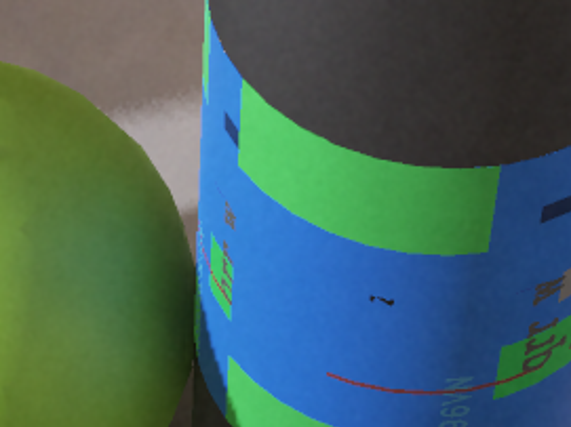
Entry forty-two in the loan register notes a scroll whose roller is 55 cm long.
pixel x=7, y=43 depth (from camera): 54 cm.
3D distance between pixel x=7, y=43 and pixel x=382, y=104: 18 cm.
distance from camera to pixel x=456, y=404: 42 cm.
